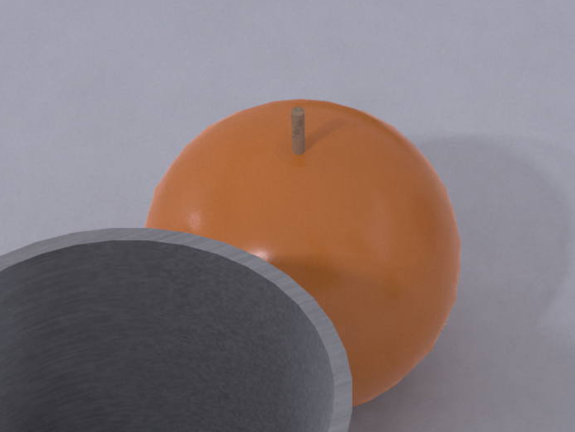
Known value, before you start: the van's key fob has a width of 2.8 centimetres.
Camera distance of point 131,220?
Approx. 65.7 centimetres.
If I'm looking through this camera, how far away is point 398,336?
Approx. 58.9 centimetres.
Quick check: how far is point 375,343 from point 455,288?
Approx. 2.5 centimetres.
